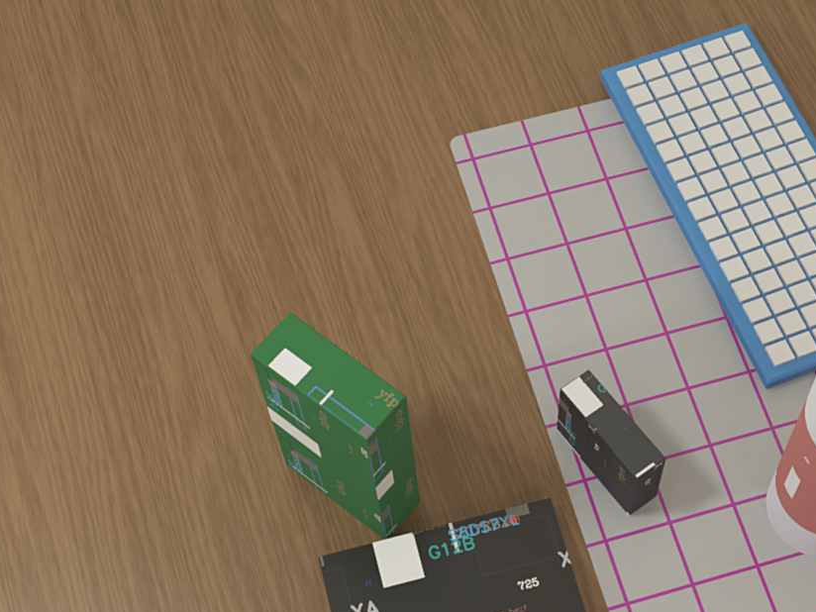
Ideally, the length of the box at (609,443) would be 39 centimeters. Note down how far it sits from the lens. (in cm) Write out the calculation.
True size ≈ 9.9 cm
Opposite edges: (563, 387), (654, 495)
Size in the image = sqrt((654 - 563)^2 + (495 - 387)^2) = 141 px
Focal length ≈ 1500 px
Depth = focal length * true size / size in the image = 1500 * 9.9 / 141 = 105.3 cm
